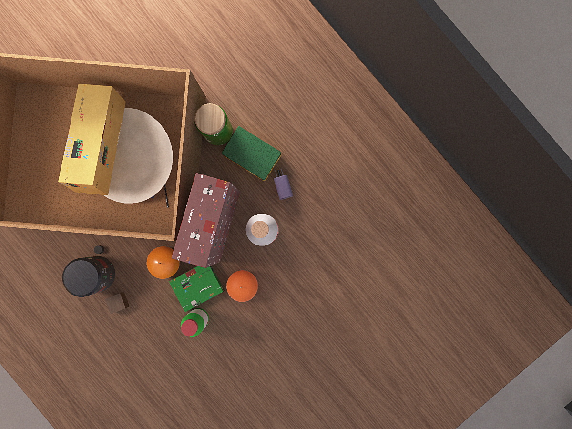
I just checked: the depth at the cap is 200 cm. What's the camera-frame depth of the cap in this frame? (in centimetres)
The camera is 200 cm from the cap.

